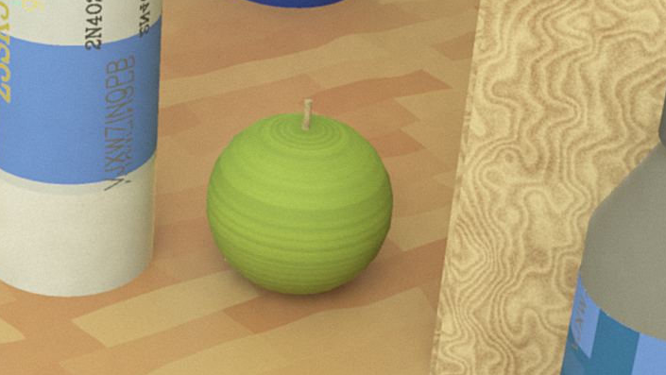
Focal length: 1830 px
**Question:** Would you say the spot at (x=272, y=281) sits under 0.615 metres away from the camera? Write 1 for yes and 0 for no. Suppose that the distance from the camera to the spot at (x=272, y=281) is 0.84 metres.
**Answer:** 0

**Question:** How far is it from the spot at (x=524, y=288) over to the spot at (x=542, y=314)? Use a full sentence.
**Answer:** A straight line from the spot at (x=524, y=288) to the spot at (x=542, y=314) would be 0.013 metres long.

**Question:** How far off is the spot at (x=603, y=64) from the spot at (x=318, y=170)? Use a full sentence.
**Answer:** As the crow flies, the spot at (x=318, y=170) to the spot at (x=603, y=64) is 0.166 metres.

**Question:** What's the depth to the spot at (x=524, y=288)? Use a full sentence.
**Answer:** The z-distance from the camera to the spot at (x=524, y=288) is 0.764 metres.

